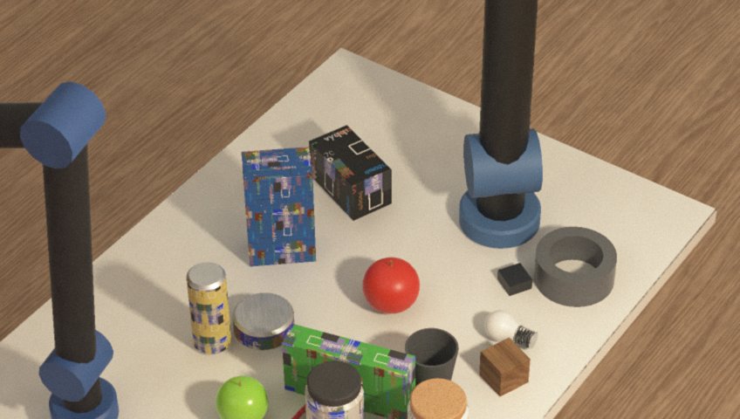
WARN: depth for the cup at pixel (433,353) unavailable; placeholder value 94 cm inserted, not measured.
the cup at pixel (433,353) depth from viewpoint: 247 cm.
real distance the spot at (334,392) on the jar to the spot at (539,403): 30 cm.
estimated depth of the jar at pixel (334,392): 232 cm.
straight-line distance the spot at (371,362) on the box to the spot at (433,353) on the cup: 12 cm.
